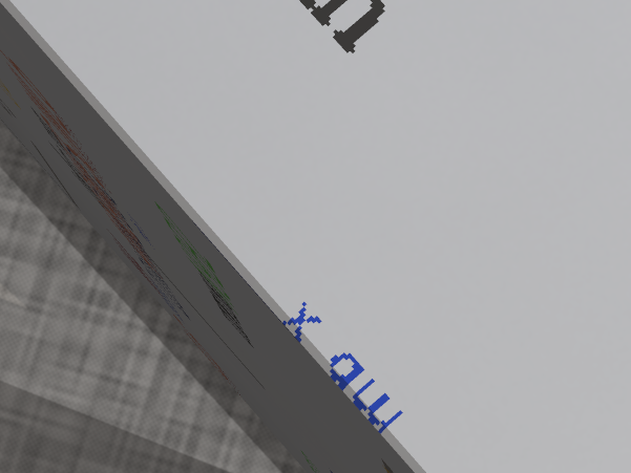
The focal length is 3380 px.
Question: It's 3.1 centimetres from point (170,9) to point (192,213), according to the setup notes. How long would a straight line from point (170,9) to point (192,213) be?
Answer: A string stretched from point (170,9) to point (192,213) would measure 3.1 centimetres.

